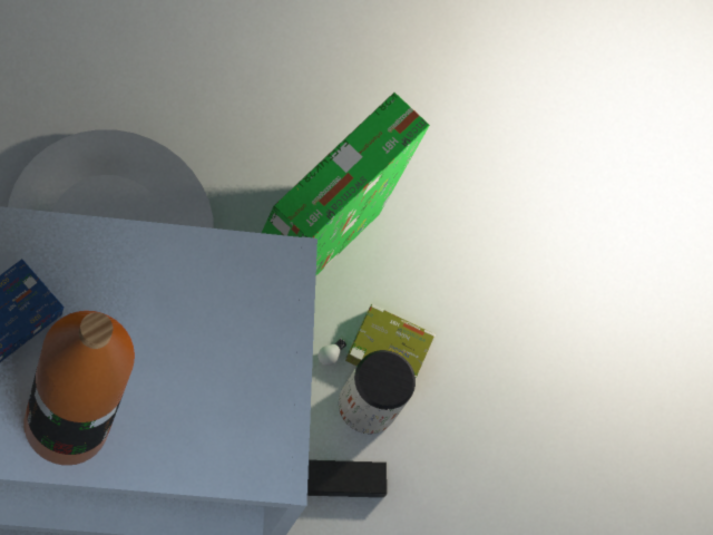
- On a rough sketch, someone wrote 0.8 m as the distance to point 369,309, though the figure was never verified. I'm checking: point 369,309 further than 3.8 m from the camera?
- nope
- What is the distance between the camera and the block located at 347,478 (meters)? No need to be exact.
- 3 m
